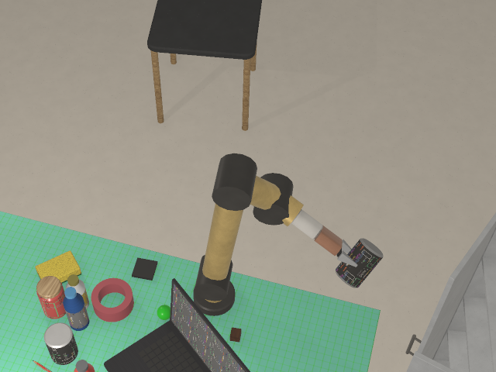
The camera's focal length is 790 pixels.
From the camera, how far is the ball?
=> 220 centimeters.
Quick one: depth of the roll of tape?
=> 225 centimeters.
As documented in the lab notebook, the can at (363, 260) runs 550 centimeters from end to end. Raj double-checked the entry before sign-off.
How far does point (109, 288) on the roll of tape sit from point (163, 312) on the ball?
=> 18 centimeters.
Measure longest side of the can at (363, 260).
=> About 12 centimeters, going by the photo. Is 550 centimeters a typo?
